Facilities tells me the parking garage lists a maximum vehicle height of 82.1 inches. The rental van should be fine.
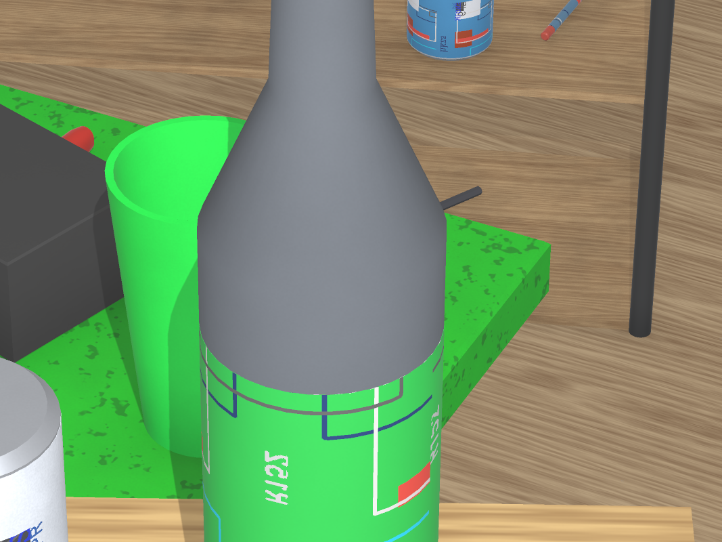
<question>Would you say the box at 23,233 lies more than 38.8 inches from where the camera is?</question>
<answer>Yes.</answer>
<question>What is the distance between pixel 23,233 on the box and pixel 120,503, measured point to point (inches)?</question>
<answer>4.8</answer>
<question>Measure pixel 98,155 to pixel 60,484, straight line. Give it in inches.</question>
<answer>13.8</answer>
